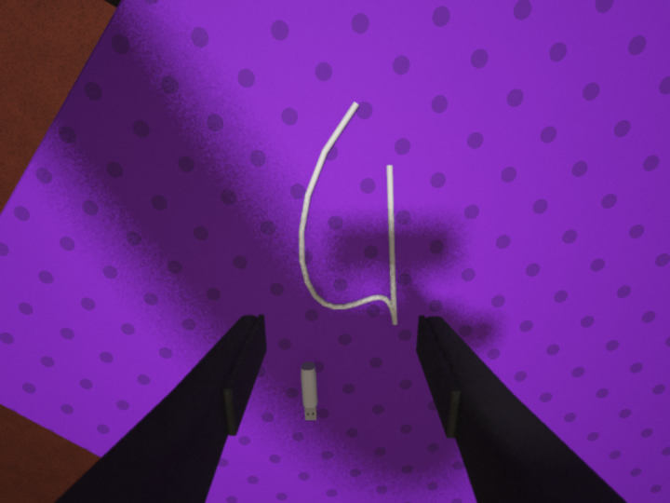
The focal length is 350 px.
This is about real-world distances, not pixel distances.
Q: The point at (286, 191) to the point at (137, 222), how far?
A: about 3.6in
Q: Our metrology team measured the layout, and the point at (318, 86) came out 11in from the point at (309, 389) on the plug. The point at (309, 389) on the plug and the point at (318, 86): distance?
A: 11in
